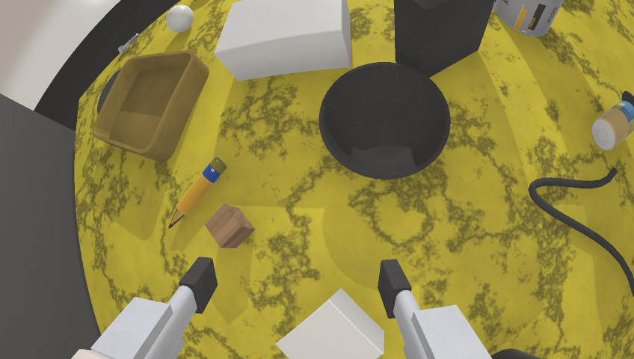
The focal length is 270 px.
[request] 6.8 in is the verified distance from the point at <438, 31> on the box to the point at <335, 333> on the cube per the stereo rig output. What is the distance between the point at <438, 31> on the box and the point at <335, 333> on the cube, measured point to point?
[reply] 6.8 in.
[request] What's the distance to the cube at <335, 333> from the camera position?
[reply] 4.4 in.
